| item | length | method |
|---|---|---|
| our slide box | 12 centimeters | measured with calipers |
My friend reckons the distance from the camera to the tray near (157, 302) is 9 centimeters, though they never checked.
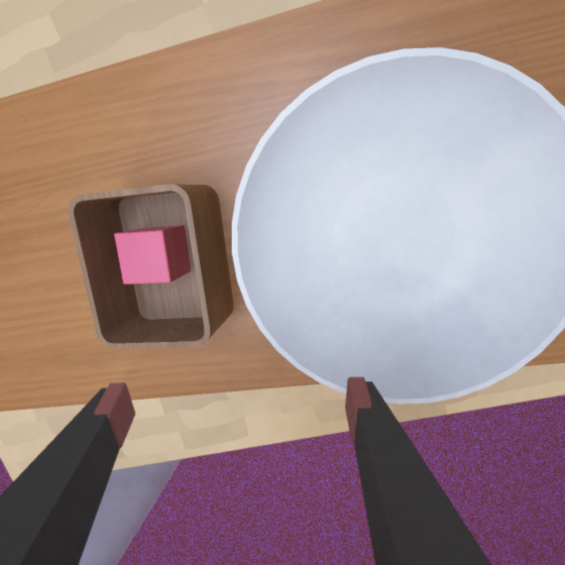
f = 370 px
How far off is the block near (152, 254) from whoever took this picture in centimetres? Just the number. 22
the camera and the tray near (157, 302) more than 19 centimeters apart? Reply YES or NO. YES.
